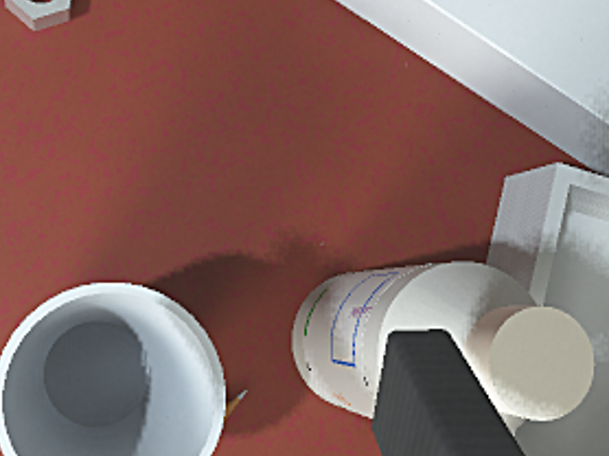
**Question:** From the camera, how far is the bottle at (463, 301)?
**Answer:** 23.1 centimeters

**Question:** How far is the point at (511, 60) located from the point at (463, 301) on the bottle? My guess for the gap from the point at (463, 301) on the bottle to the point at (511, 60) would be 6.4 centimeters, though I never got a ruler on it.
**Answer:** 12.9 centimeters

